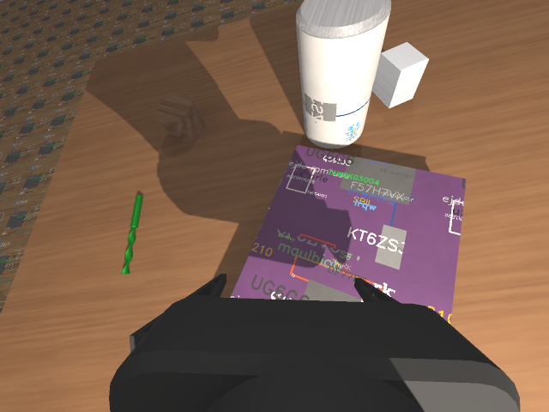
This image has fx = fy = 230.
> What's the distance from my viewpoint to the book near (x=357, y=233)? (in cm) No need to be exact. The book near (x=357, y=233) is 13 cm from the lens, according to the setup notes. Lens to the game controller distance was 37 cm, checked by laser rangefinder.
13 cm.
